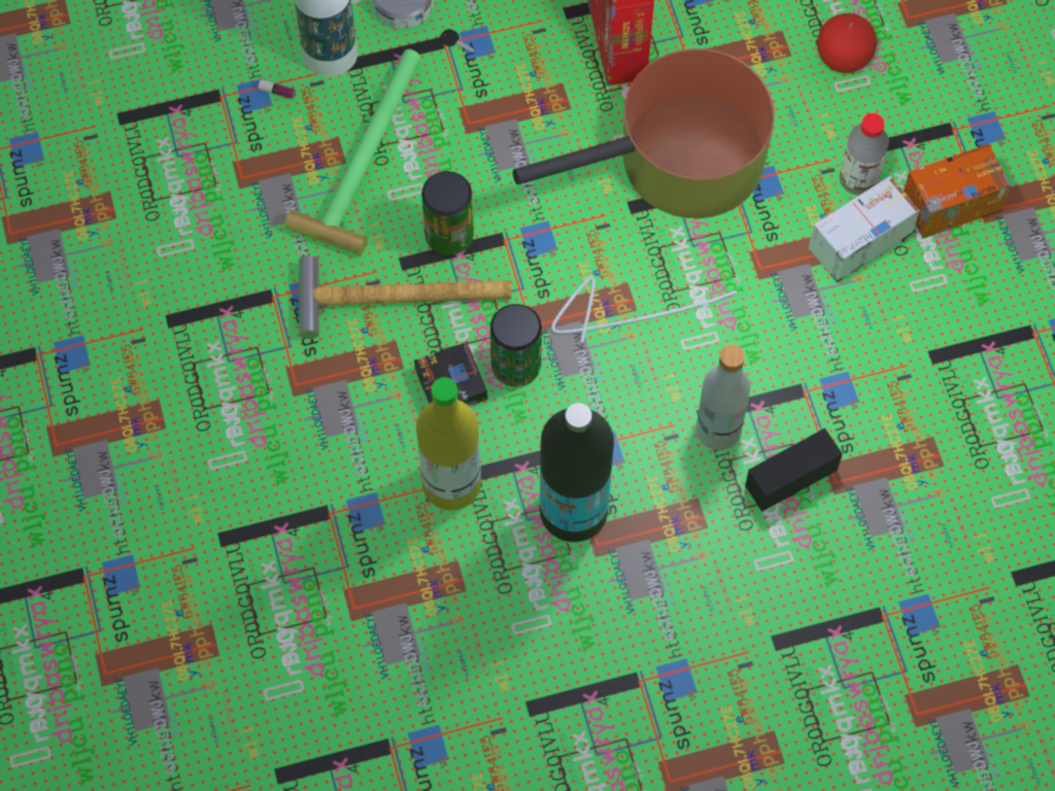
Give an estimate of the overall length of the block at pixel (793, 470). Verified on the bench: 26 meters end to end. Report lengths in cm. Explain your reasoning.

26 meters can't be right, so I'll go by the picture.
Distance from the camera ~ 307.6 cm
Edges: (750, 493), (836, 445)
Span in the image = sqrt((836 - 750)**2 + (493 - 445)**2) = 98 px
Focal length ~ 2420 px
Physical span = distance from the camera * span in the image / focal length = 307.6 * 98 / 2420 = 12.5 cm
